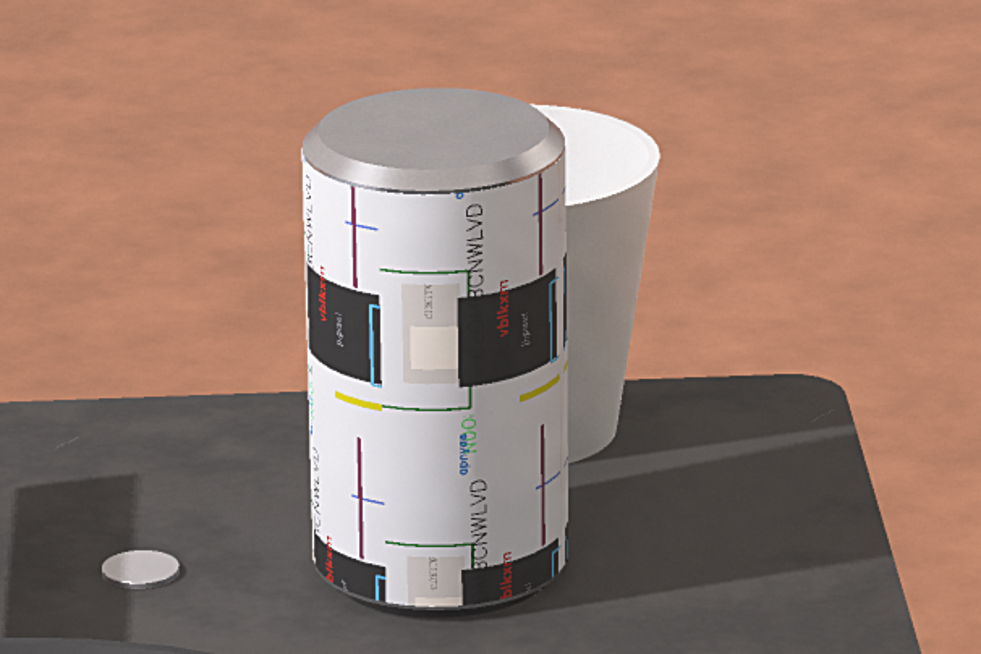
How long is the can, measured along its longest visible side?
Approx. 13 cm
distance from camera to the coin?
Approx. 154 cm
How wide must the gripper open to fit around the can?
Approx. 6 cm
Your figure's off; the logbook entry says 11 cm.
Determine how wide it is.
11 cm
